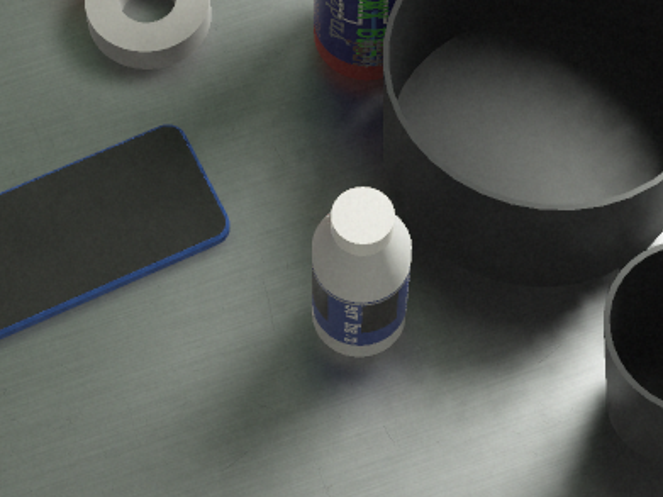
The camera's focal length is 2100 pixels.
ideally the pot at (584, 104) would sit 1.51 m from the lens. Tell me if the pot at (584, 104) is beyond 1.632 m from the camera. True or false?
False
